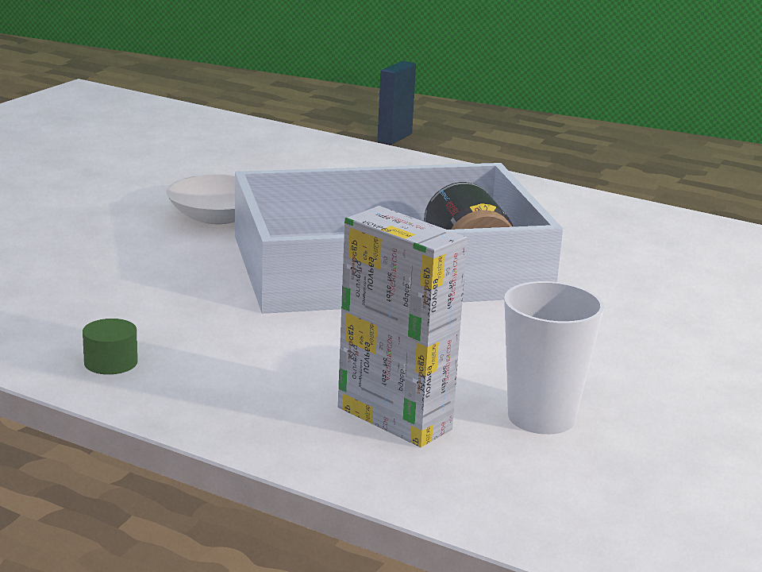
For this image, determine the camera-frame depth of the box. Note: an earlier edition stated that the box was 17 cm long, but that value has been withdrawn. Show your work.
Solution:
Real span ≈ 17.8 cm
Opposite edges: (390, 432), (407, 215)
Apparent span = √((407 − 390)² + (432 − 215)²) = 218 px
Focal length ≈ 1330 px
Distance from the camera = focal length × real span / apparent span = 1330 × 17.8 / 218 = 108.6 cm
